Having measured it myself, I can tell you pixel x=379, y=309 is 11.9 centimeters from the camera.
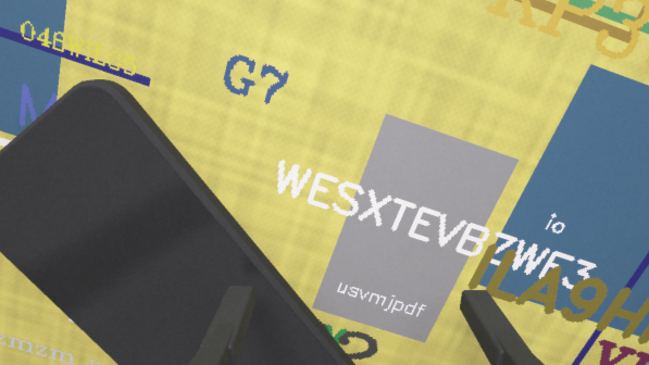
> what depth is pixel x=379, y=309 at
That's 11.9 centimeters.
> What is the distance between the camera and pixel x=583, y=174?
10.3 centimeters.
